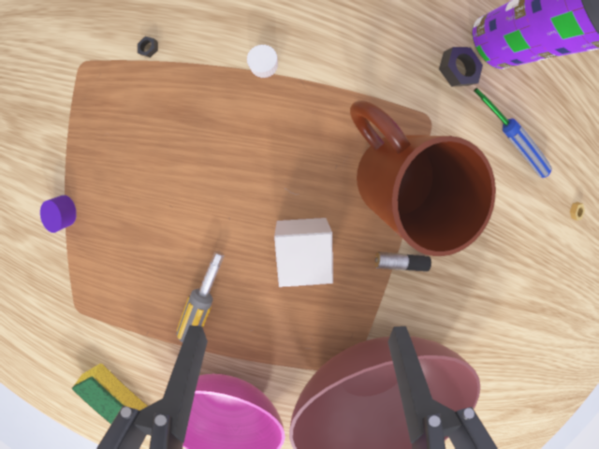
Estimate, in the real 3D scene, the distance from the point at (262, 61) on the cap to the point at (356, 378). 312mm
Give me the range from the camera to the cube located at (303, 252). 205mm
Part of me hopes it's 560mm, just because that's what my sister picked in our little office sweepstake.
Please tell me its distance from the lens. 205mm
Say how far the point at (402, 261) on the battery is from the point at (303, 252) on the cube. 91mm
